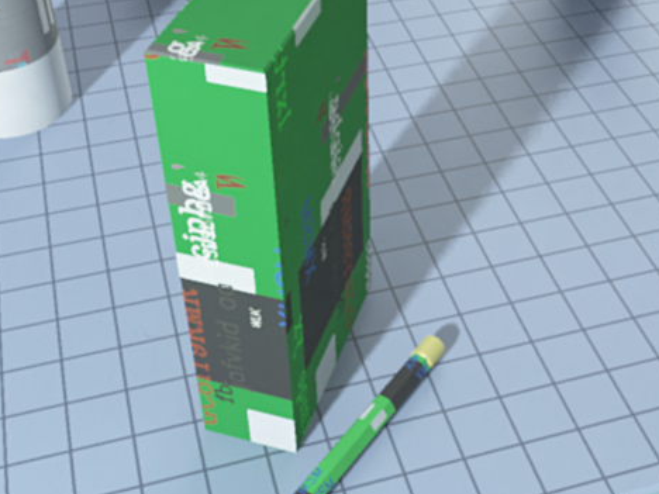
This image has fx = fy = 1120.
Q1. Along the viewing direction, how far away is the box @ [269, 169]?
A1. 34.2 cm.

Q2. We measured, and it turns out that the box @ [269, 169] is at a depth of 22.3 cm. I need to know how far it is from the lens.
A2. 22.3 cm.

